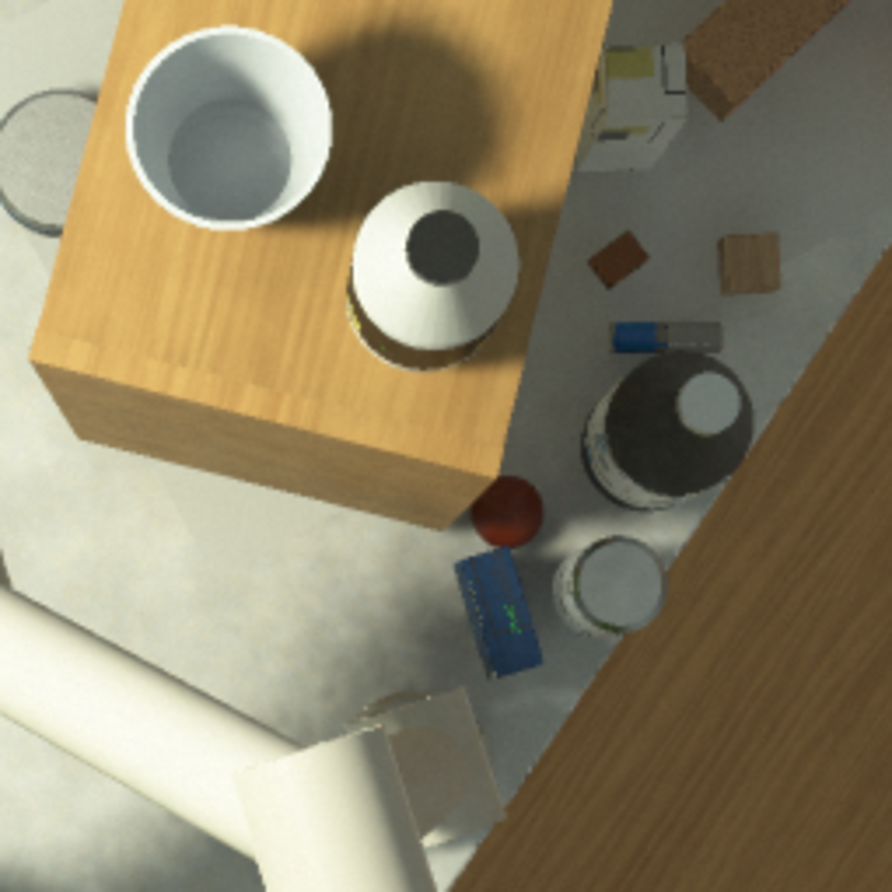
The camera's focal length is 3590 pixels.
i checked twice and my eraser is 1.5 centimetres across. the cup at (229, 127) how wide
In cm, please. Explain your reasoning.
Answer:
Distance ≈ 157.1 cm
Edge pixels: (127, 129), (330, 129)
Apparent span = 330 - 127 = 203 px
Physical span = distance × apparent span / focal length = 157.1 × 203 / 3590 = 8.9 cm
